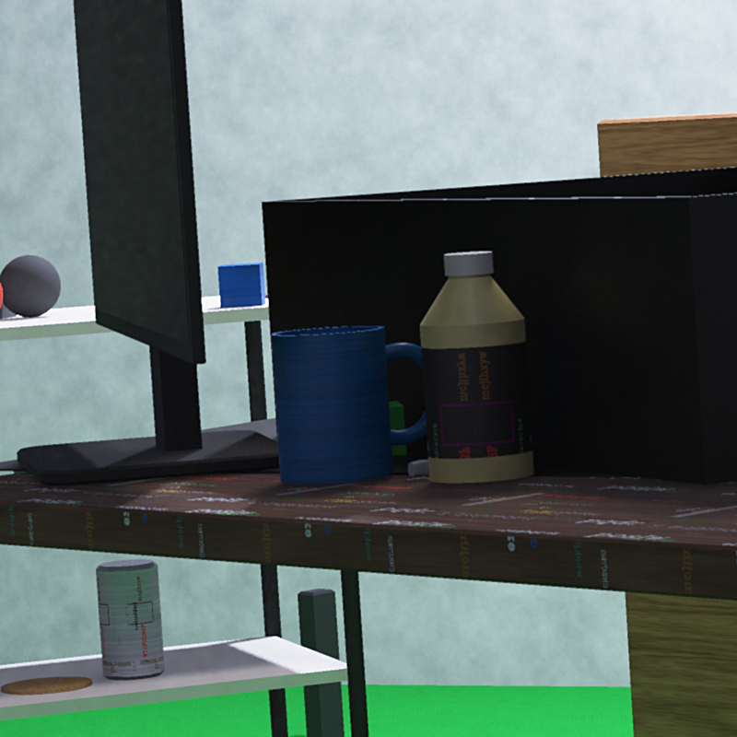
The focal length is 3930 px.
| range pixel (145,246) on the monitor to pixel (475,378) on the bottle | 0.3 metres. |
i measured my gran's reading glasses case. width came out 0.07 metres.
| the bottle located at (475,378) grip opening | 0.06 metres. |
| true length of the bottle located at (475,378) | 0.14 metres. |
